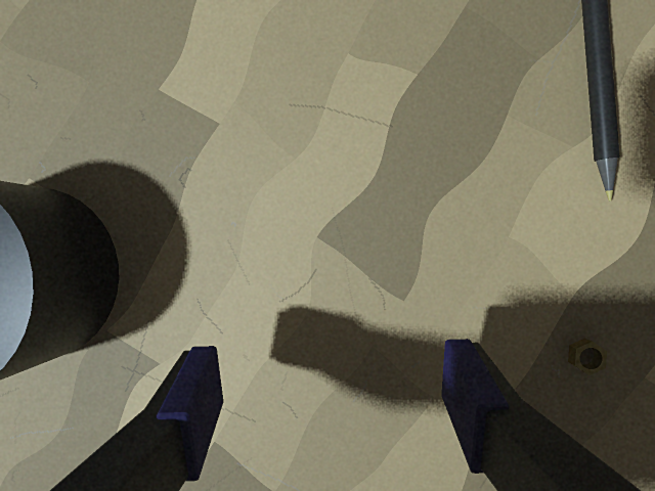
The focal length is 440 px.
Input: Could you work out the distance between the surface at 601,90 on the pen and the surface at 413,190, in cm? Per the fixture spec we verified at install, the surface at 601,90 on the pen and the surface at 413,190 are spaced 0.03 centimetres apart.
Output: Roughly 6.5 centimetres. The 0.03 centimetres figure must have the wrong number or unit.
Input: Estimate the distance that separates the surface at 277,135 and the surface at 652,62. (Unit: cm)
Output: 12.6 centimetres.
